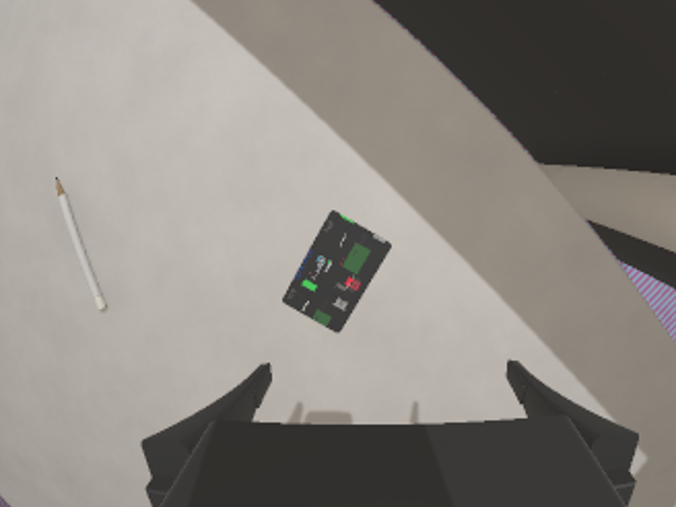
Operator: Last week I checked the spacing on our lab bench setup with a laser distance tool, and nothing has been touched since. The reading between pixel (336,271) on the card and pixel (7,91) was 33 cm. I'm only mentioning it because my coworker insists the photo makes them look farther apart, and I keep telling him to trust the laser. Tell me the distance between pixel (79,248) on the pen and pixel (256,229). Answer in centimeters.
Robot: 15
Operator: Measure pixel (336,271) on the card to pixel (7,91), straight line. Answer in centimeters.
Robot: 33
